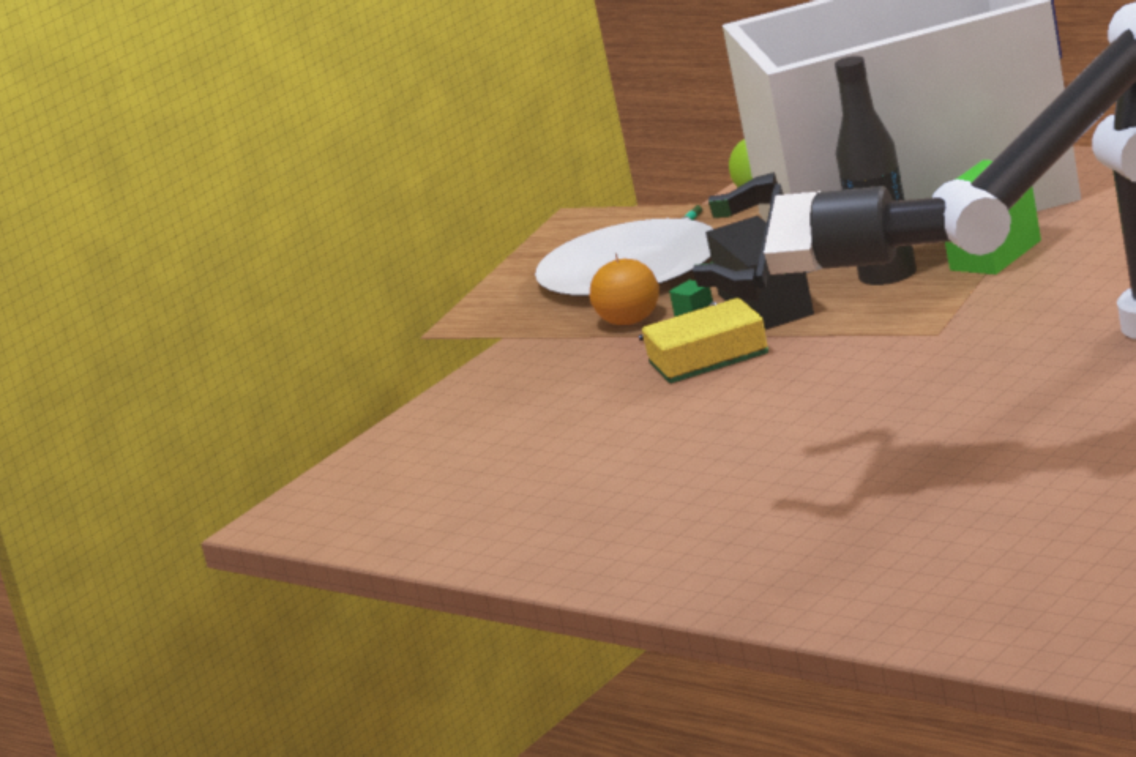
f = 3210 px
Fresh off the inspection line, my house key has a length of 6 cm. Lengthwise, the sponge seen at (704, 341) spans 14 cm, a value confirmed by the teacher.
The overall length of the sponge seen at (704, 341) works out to 14 cm.
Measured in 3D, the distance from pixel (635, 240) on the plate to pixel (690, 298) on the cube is 31 cm.
